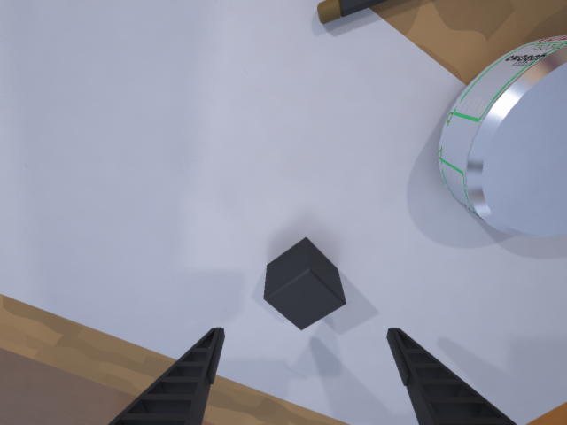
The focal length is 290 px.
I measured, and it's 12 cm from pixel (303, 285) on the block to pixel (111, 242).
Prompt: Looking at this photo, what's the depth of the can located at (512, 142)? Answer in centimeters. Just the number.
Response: 11.3

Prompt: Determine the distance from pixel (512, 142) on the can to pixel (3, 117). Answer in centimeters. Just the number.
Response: 23.1

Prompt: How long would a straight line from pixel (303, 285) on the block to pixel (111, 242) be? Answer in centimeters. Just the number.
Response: 12

